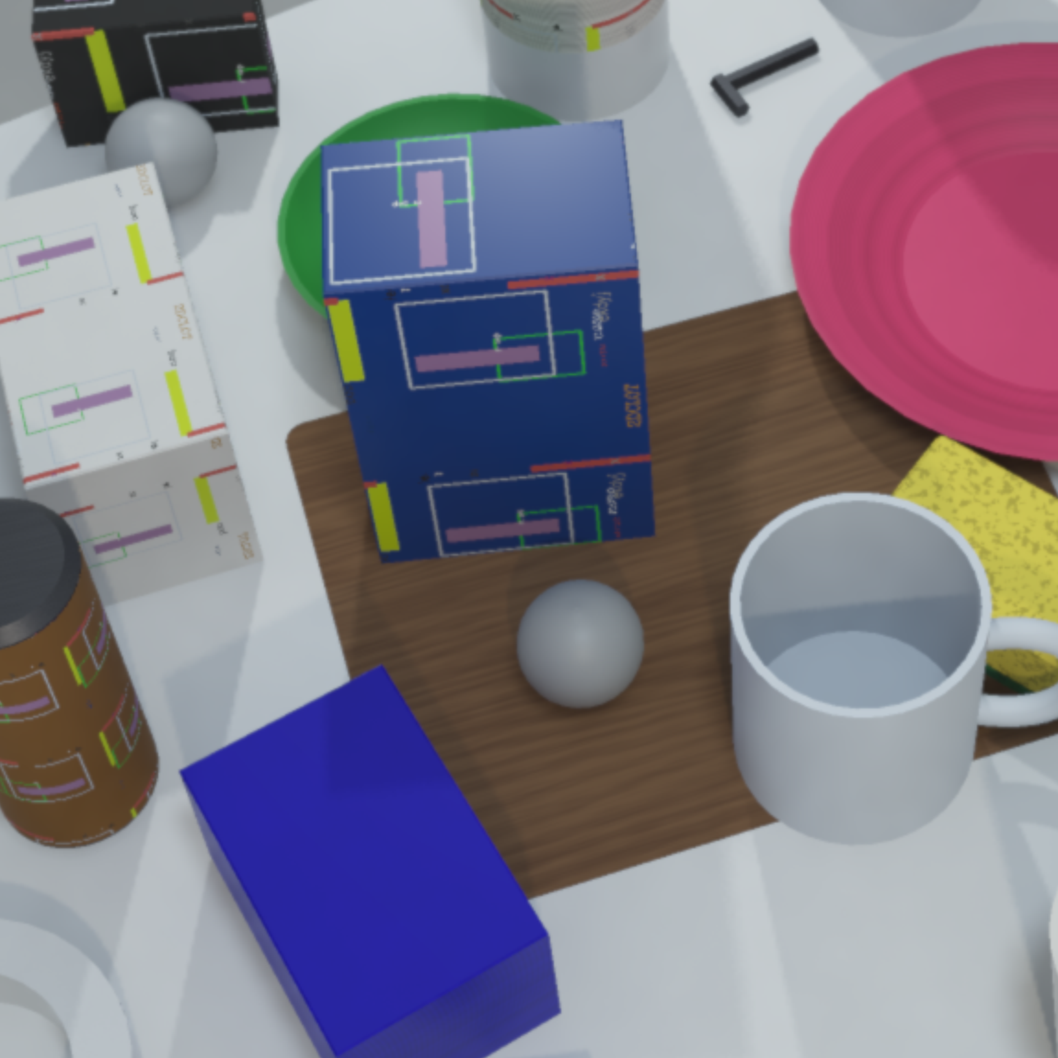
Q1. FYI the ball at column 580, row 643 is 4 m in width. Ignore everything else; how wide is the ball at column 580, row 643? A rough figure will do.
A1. Roughly 4 cm. The 4 m figure must have the wrong number or unit.

